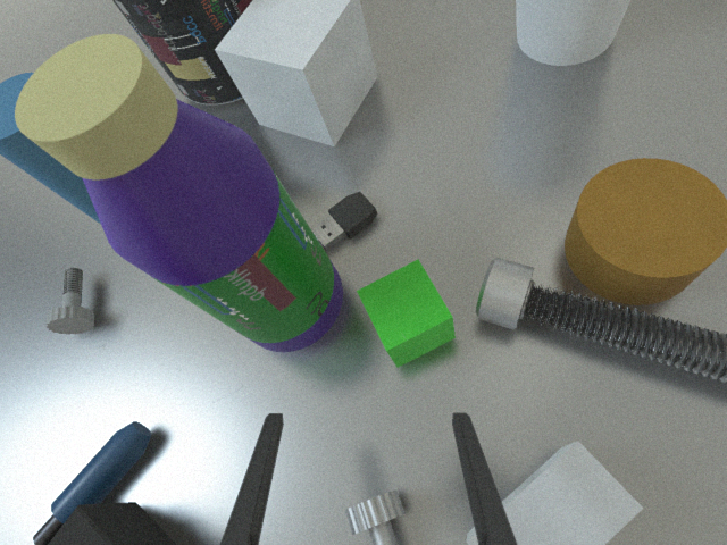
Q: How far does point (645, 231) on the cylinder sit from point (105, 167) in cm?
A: Roughly 16.6 centimeters in a straight line.
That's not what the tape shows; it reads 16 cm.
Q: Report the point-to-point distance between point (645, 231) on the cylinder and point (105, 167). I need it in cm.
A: Straight line: 16 centimeters.
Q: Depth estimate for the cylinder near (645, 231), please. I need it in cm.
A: 15.5 centimeters from the camera.
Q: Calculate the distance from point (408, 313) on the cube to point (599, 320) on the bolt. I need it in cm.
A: It comes to 6.4 centimeters.
